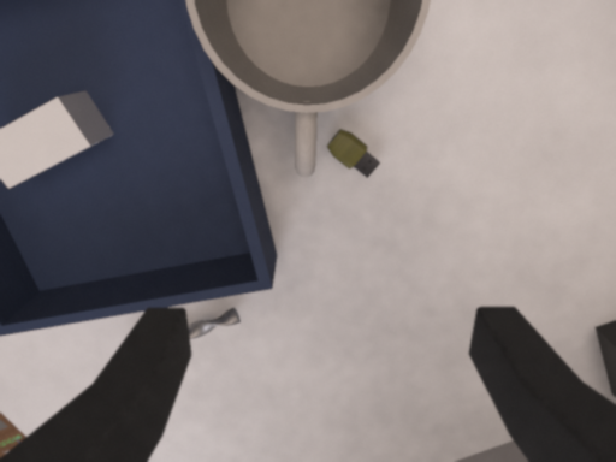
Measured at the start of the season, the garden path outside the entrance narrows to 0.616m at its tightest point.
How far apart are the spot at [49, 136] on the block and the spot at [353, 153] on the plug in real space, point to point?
~0.163m
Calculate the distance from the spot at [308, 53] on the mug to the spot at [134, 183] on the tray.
~0.131m
